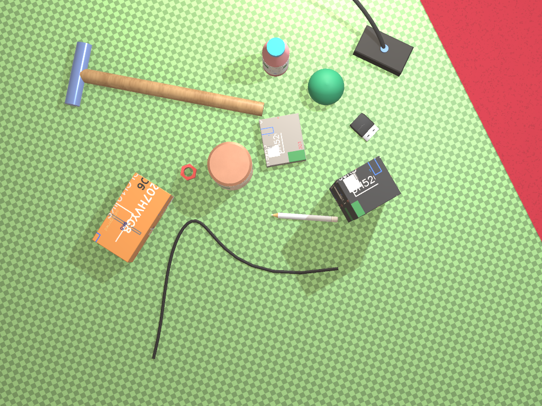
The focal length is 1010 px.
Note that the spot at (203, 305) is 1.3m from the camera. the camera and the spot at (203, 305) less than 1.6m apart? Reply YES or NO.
YES
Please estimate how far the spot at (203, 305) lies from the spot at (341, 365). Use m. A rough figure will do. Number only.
0.2
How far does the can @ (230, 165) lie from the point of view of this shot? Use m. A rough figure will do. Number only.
1.2
